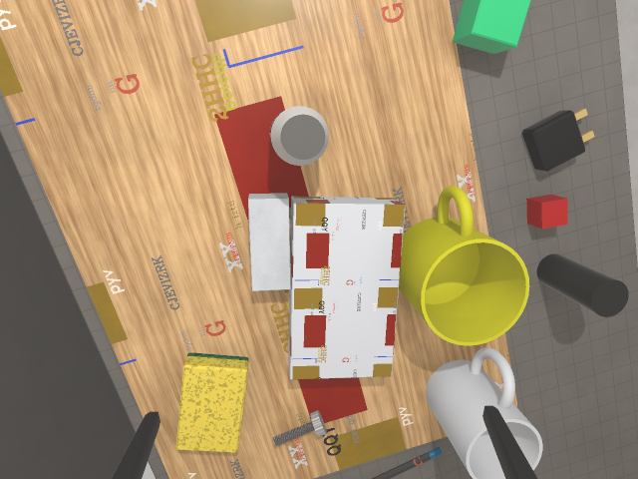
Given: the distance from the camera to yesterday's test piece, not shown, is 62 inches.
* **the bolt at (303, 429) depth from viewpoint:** 18.1 inches
